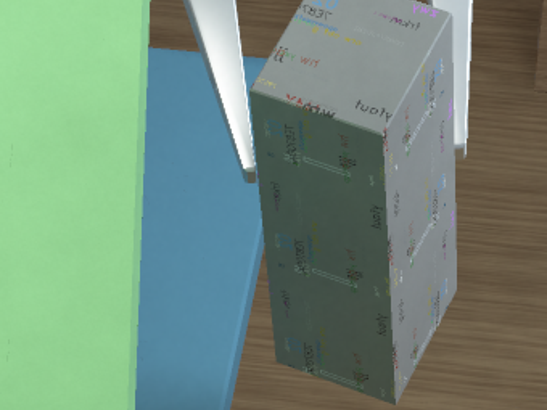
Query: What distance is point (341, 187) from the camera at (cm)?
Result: Its depth is about 141.3 cm.
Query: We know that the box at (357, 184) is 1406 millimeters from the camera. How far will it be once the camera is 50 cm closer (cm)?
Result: It works out to 90.6 cm.
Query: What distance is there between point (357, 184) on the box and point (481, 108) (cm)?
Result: It comes to 222.1 cm.
